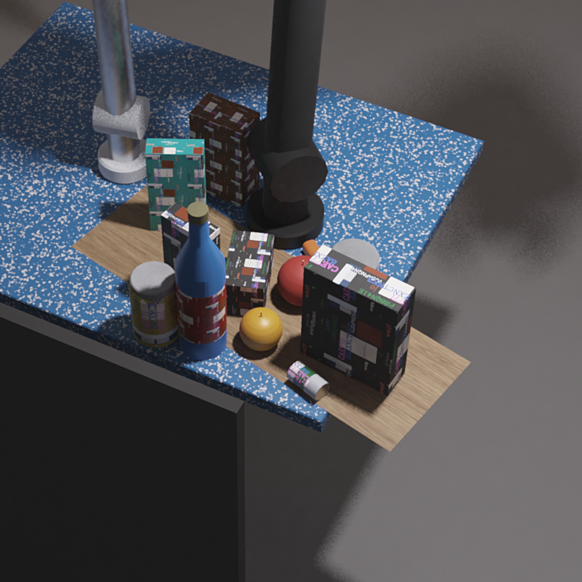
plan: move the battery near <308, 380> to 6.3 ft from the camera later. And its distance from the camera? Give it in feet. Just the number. 7.1
